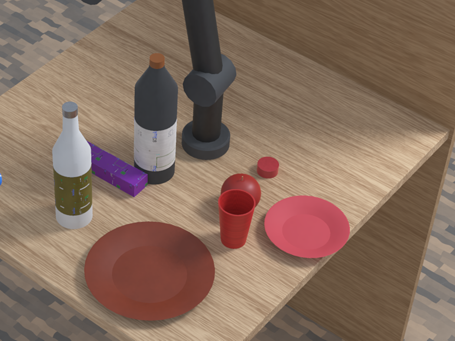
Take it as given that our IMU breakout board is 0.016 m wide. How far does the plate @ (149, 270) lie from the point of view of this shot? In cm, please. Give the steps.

Physical span ~ 25.6 cm
Edges: (84, 270), (214, 270)
Apparent span = 214 - 84 = 130 px
Focal length ~ 1240 px
Depth = focal length * physical span / apparent span = 1240 * 25.6 / 130 = 244.2 cm
